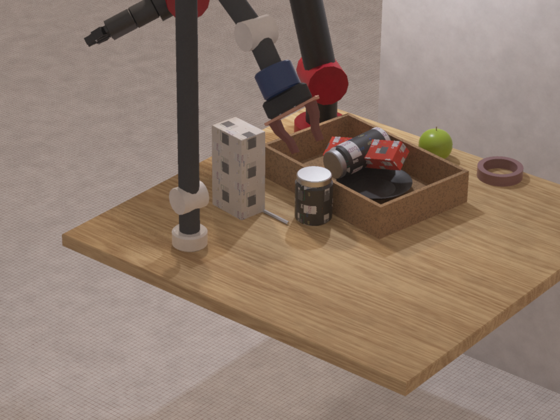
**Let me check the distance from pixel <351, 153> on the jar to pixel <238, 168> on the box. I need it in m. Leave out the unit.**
0.29

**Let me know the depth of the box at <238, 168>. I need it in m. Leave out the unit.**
3.73

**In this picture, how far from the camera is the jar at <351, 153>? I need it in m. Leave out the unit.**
3.88

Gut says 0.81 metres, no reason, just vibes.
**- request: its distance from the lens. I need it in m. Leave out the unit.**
3.88

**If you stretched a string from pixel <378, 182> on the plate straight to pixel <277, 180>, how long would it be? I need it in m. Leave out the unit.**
0.22

